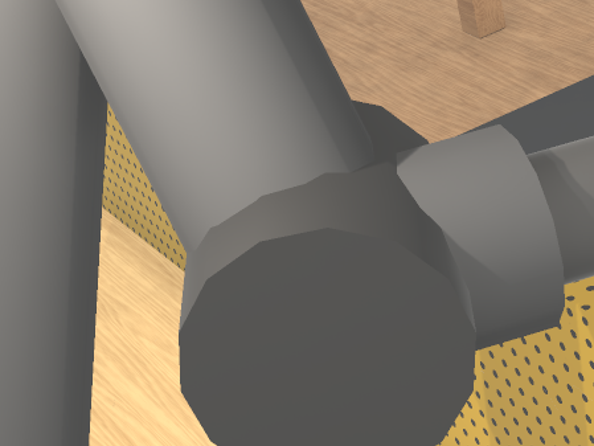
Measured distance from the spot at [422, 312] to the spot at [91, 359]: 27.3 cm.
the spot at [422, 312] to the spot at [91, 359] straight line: 27.3 cm.
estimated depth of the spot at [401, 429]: 82.2 cm.
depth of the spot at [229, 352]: 80.4 cm.
